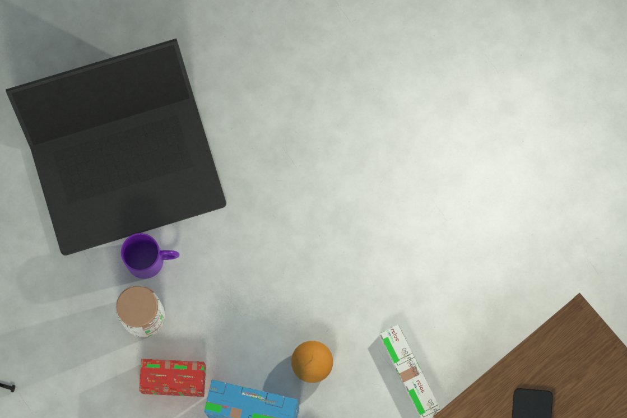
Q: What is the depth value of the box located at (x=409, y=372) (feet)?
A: Approximately 15 ft.
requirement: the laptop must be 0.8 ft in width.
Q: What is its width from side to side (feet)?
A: Maybe 1.1 ft.
